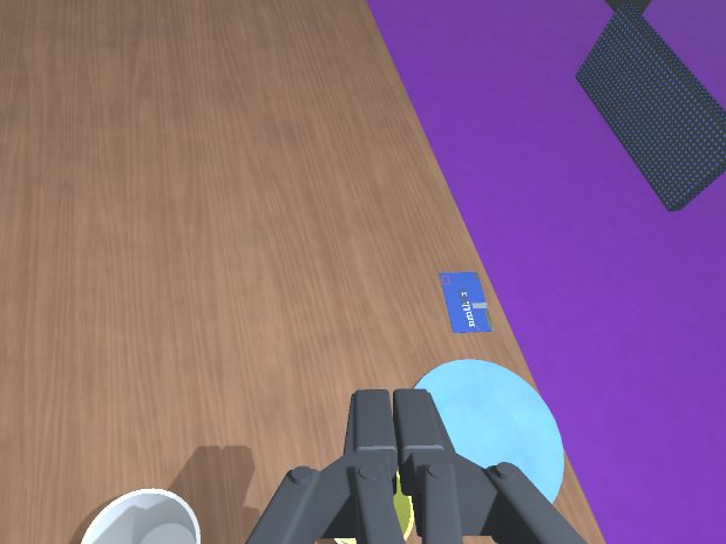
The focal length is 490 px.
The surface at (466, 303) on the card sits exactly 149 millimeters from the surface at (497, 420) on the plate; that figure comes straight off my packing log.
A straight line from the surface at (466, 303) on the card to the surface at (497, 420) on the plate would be 149 millimeters long.
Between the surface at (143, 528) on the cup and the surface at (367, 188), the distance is 481 millimeters.
